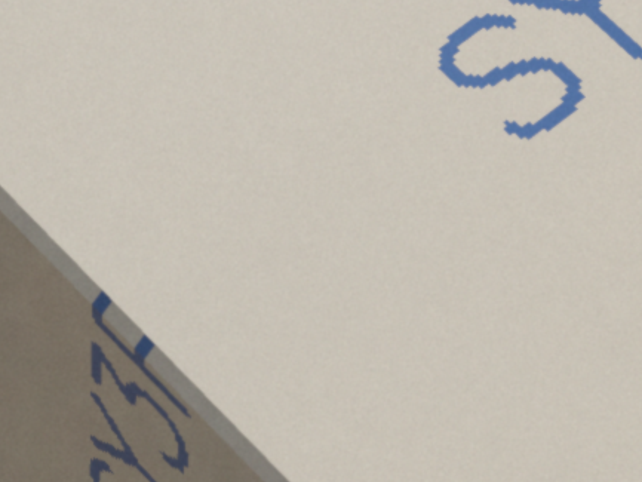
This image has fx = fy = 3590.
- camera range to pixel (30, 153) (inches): 8.3
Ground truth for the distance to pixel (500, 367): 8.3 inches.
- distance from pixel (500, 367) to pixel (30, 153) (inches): 1.2
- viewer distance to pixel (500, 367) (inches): 8.3
